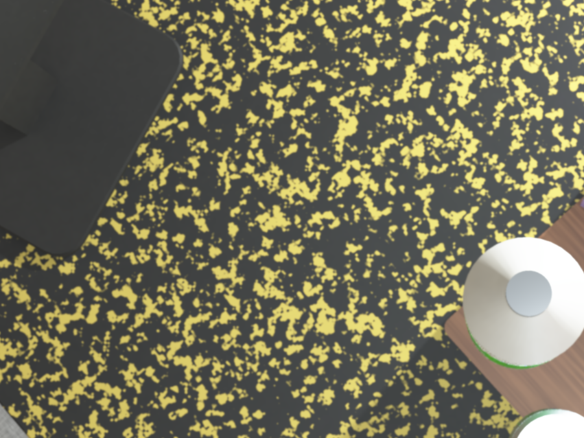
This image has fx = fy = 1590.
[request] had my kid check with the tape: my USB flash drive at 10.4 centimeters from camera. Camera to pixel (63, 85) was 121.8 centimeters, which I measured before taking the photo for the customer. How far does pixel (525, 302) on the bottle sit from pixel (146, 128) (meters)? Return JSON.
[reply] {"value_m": 0.41}
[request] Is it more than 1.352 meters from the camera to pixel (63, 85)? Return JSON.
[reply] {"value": false}
